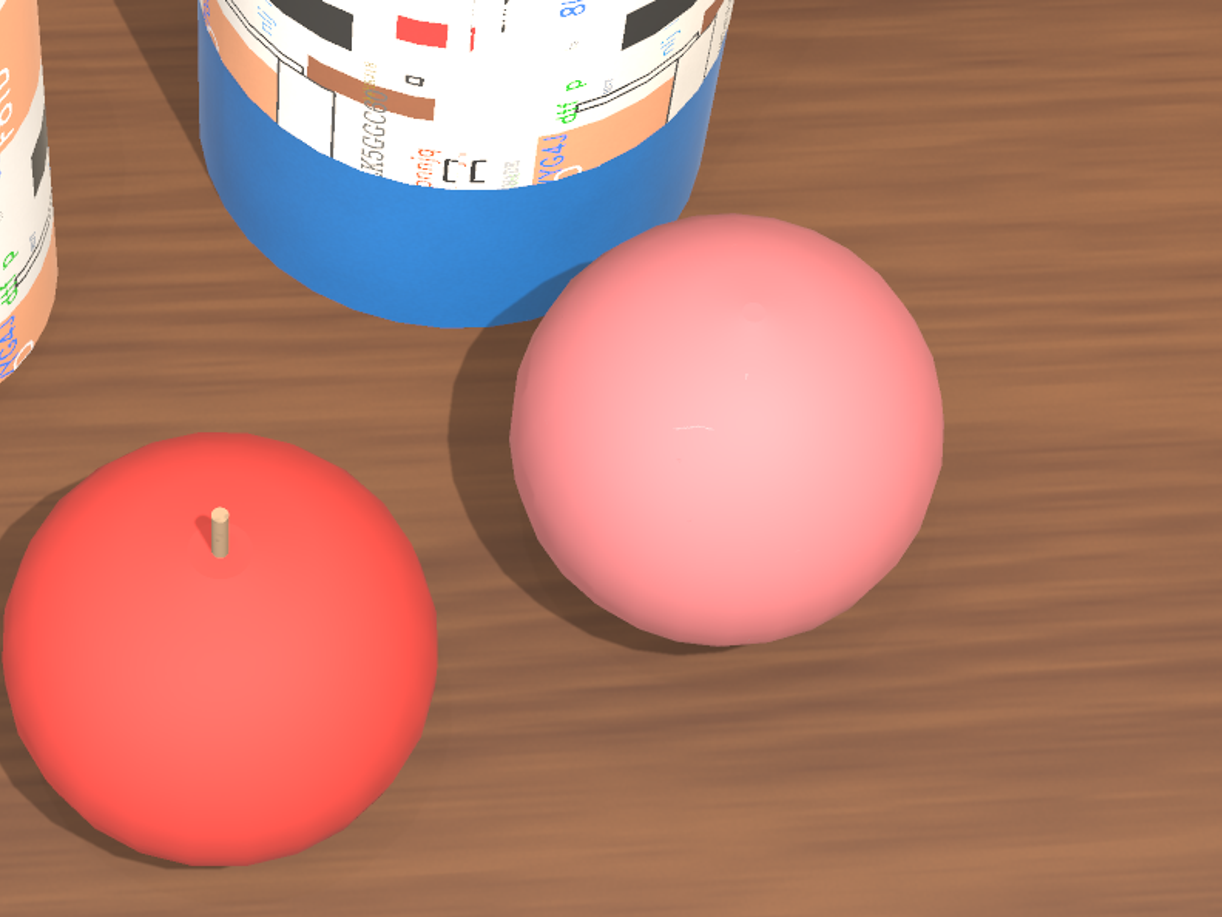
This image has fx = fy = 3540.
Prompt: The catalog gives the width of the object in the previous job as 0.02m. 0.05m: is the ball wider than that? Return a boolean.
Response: True

